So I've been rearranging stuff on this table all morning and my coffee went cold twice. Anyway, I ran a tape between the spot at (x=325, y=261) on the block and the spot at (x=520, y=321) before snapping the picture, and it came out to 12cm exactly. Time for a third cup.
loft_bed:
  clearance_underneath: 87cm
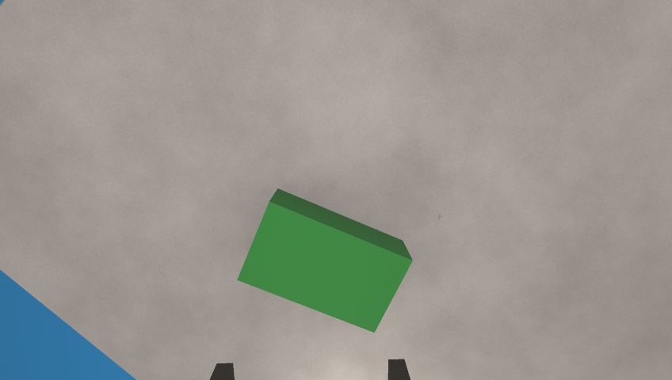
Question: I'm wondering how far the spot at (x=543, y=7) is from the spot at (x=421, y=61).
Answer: ~5.8cm

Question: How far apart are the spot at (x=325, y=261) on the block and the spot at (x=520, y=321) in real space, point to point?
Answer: 12cm

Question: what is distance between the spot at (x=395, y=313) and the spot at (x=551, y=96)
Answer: ~13.6cm

